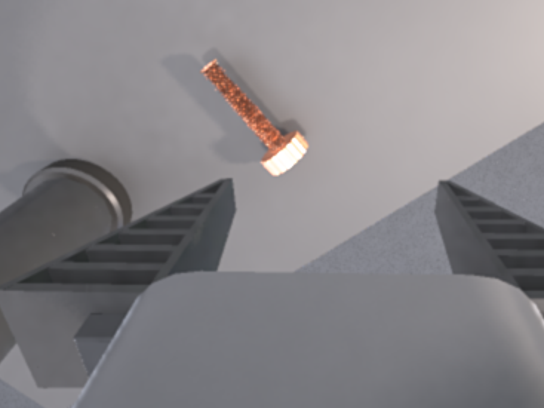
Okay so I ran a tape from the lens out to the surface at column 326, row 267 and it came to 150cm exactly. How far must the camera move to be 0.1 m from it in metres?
1.4
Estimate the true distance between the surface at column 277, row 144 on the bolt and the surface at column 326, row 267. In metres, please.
1.233
